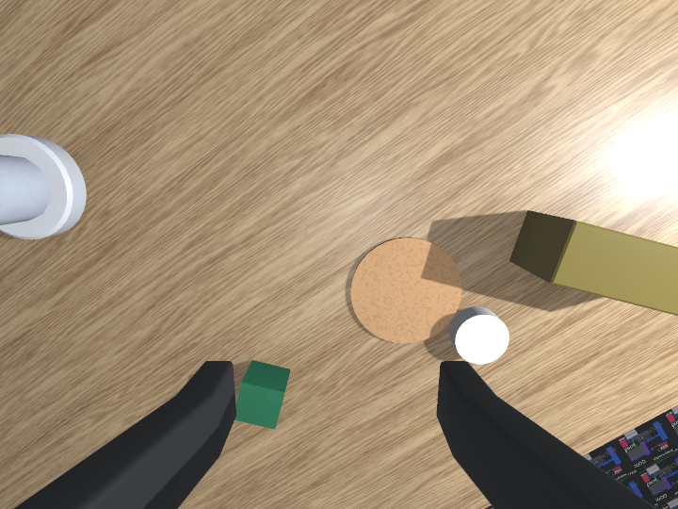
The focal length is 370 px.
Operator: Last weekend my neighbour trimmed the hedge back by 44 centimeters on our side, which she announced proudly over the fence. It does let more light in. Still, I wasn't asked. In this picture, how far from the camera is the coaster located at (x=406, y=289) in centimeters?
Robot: Approximately 34.8 centimetres.
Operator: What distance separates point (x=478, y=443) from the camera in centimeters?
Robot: Somewhere near 9.8 centimetres.
